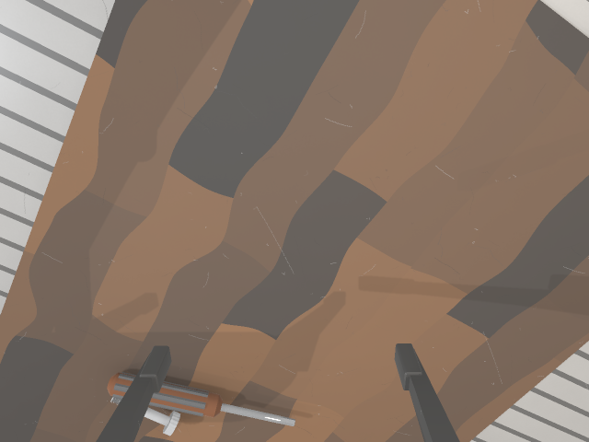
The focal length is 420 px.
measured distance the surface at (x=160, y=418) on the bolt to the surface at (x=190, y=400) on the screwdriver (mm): 31
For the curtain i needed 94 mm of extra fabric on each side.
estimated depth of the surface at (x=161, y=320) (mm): 254
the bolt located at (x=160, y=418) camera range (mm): 277
